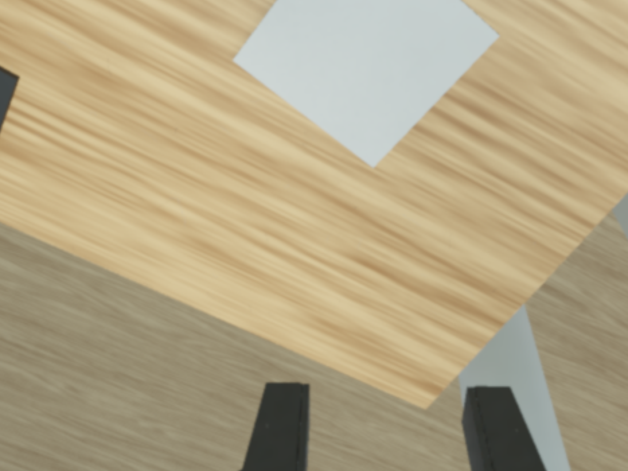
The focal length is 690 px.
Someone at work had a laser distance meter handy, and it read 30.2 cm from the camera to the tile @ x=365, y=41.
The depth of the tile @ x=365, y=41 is 30.2 cm.
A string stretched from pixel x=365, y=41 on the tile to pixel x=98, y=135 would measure 13.9 cm.
